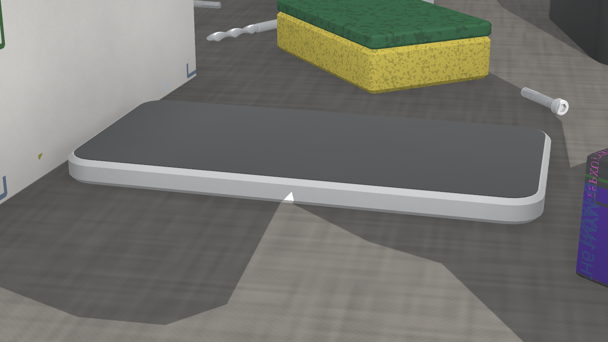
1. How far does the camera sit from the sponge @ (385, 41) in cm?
Around 42.7 centimetres.
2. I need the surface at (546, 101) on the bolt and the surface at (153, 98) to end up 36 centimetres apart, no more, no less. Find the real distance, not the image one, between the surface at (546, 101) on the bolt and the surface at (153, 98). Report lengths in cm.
Around 15.6 centimetres.
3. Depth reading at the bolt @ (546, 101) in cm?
Around 41 centimetres.
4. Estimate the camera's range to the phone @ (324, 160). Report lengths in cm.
Around 33.2 centimetres.
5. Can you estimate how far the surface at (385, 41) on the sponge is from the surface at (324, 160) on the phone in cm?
Around 11.1 centimetres.
